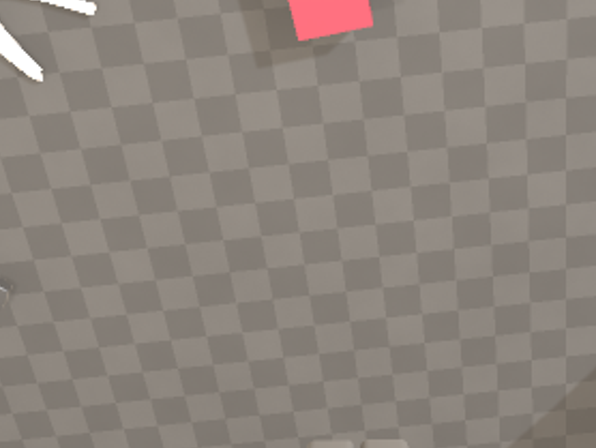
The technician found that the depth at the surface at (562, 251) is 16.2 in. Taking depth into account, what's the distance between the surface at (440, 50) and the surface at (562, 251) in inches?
5.5 in.
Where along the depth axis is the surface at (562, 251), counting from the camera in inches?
16.2 in.
